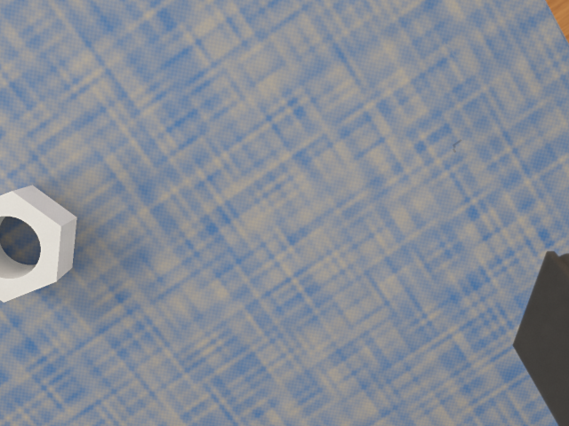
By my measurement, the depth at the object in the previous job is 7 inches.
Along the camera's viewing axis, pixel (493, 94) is 7.3 inches out.
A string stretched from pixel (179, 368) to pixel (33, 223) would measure 3 inches.
